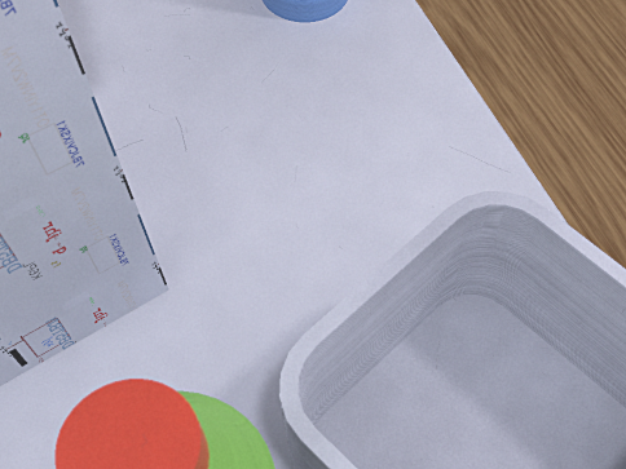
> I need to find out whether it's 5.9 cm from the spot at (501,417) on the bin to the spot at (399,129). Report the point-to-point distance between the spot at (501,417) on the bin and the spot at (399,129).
~14.5 cm
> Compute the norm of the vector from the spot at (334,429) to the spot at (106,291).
~10.1 cm
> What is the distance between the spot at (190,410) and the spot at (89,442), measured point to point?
~2.1 cm
